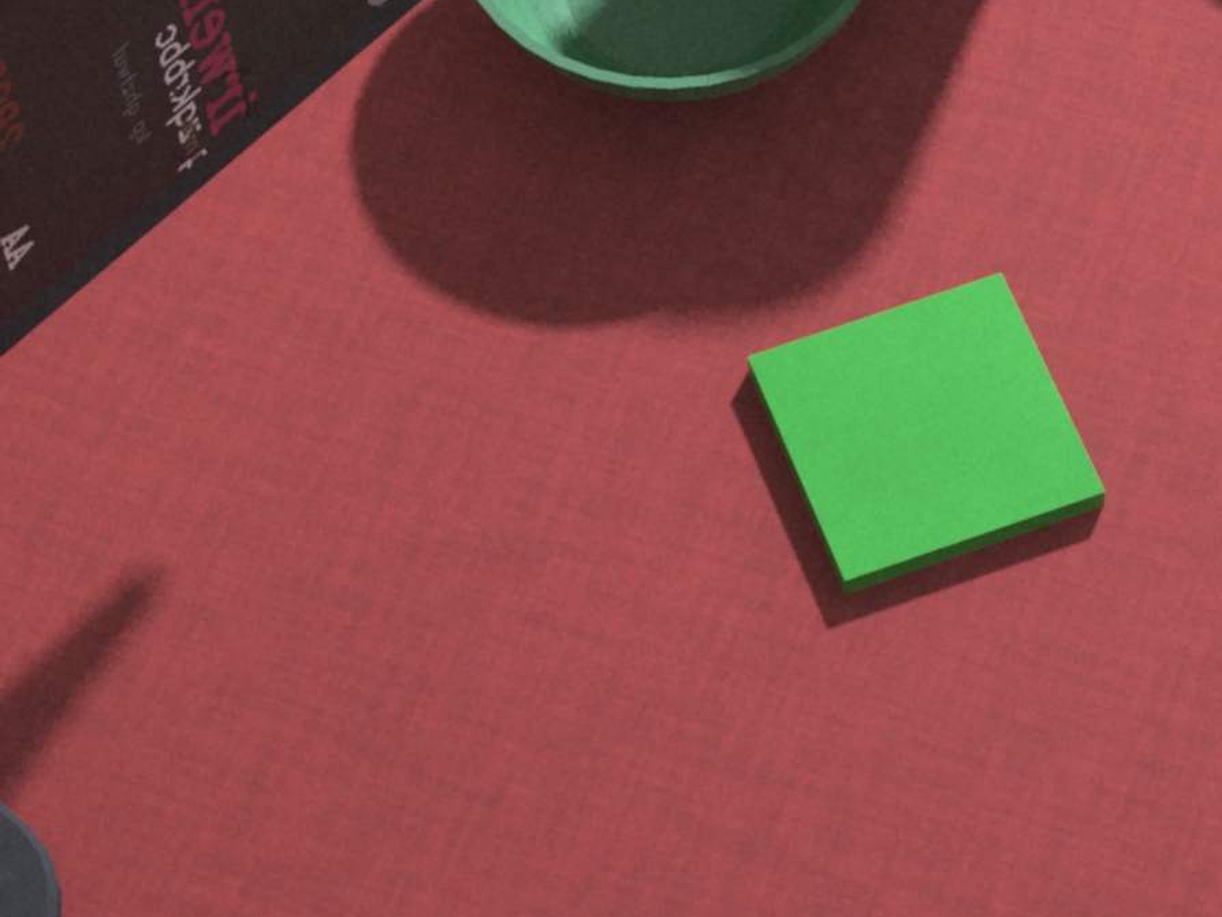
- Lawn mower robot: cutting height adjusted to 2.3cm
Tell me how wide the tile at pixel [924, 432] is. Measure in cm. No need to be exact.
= 7
